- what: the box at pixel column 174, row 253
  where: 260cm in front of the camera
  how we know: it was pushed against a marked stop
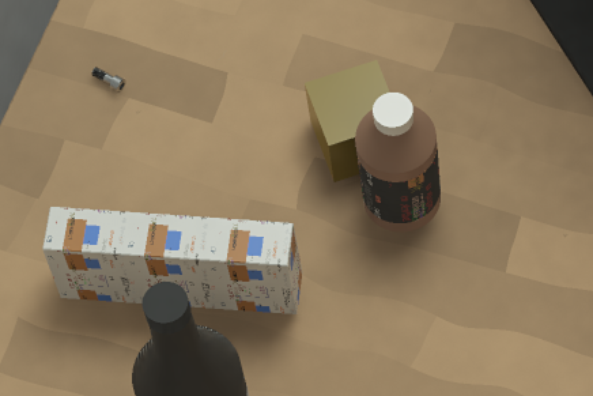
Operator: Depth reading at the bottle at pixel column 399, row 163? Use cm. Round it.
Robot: 262
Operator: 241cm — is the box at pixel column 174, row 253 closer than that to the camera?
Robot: no
